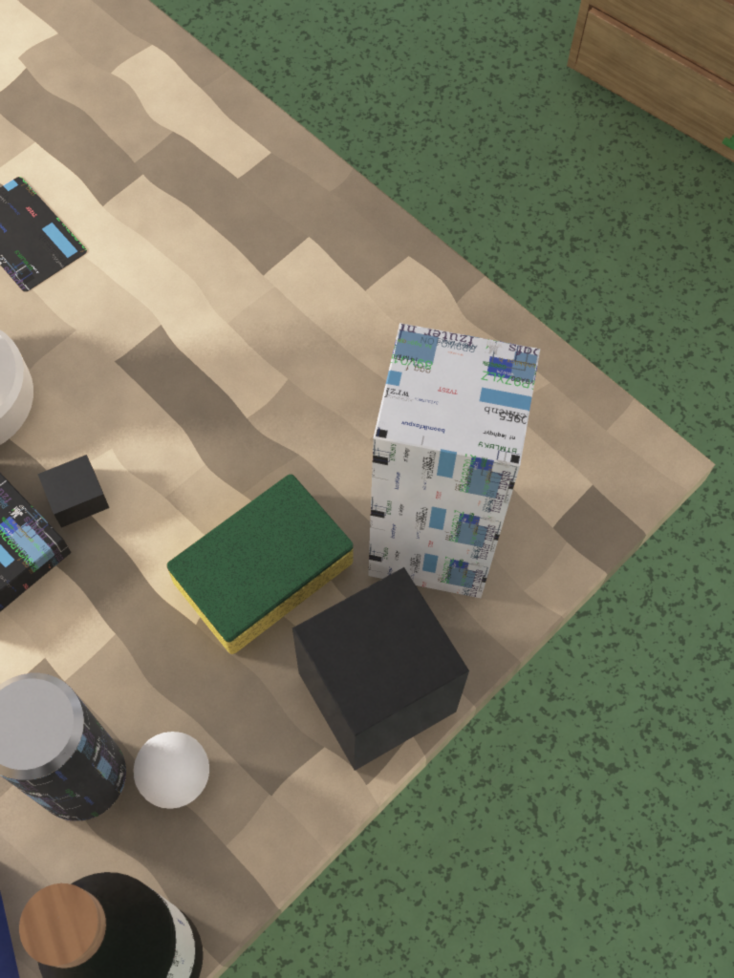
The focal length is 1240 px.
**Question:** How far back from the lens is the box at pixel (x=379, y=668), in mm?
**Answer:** The camera is 659mm from the box at pixel (x=379, y=668).

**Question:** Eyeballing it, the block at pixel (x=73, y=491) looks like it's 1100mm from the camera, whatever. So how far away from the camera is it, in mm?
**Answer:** Looks like 775mm.

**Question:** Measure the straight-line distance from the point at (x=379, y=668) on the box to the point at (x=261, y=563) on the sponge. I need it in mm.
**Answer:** ~124mm

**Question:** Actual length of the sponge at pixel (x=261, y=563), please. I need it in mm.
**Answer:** I'd say 100mm.

